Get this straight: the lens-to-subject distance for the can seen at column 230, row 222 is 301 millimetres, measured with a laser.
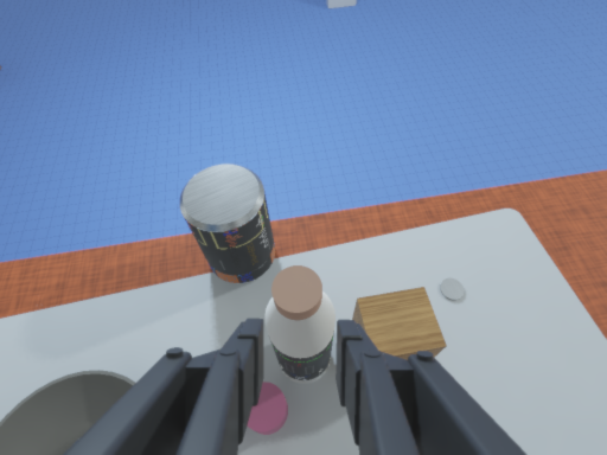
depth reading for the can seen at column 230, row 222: 301 millimetres
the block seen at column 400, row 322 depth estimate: 292 millimetres
